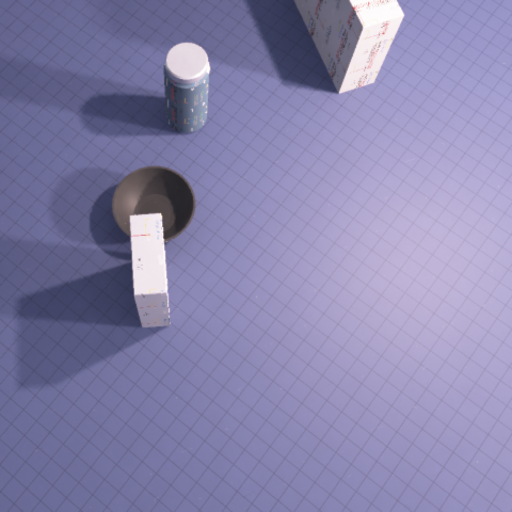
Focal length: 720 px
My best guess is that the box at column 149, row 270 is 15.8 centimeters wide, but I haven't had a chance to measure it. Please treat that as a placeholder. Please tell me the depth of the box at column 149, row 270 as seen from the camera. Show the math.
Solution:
Actual size ~ 3.9 cm
Endpoints: (133, 271), (166, 269)
Size in the image = sqrt((166 - 133)**2 + (271 - 269)**2) = 33 px
Distance = focal length * actual size / size in the image = 720 * 3.9 / 33 = 85.1 cm
